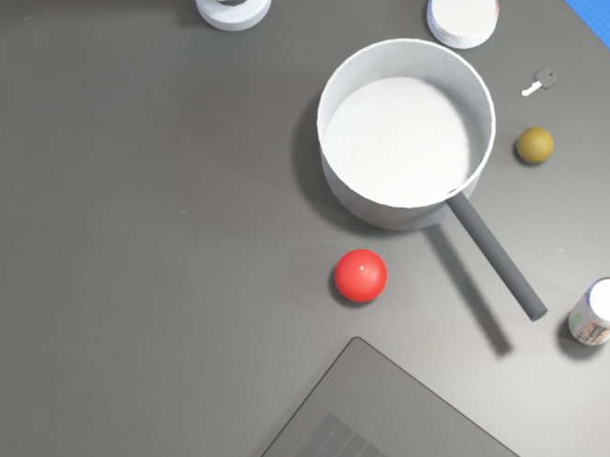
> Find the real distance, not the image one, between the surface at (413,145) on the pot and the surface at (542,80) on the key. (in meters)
0.18 m
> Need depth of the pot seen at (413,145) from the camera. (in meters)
1.79 m
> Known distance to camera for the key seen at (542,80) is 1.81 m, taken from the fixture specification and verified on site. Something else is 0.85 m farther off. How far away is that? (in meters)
2.66 m
